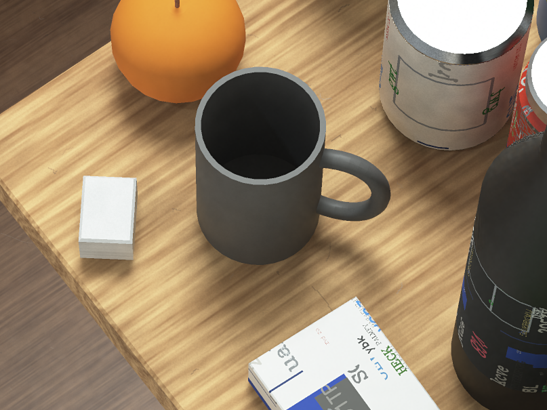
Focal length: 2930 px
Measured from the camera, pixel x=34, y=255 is 2.22 metres away.
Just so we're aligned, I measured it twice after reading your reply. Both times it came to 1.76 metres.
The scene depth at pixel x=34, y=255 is 1.76 metres.
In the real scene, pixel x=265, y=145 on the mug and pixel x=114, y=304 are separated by 0.09 metres, point to point.
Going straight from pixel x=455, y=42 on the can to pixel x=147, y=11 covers 0.13 metres.
